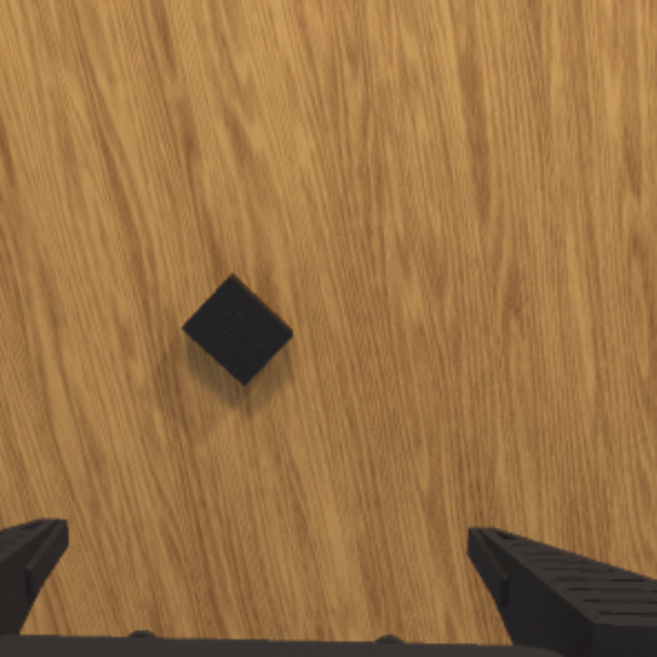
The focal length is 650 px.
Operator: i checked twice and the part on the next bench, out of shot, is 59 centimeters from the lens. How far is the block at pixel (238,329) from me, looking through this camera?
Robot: 35.5 centimeters
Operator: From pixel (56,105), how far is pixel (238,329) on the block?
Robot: 15.8 centimeters
